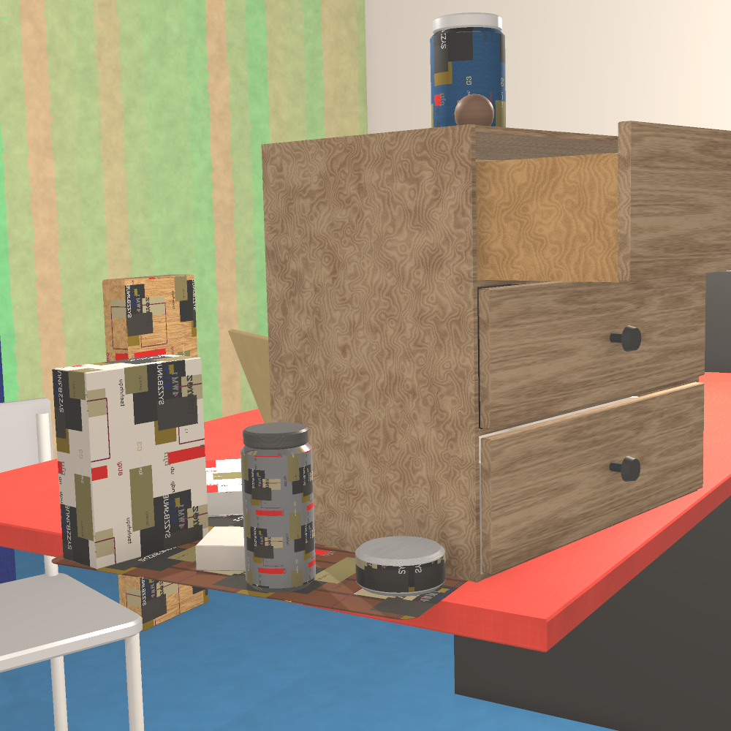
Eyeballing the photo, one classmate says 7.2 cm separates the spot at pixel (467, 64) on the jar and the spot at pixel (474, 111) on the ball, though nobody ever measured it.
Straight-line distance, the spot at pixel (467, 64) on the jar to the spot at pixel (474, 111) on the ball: 10 cm.
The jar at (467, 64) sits 117.8 cm from the camera.
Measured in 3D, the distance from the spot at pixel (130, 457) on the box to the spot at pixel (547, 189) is 50.3 cm.
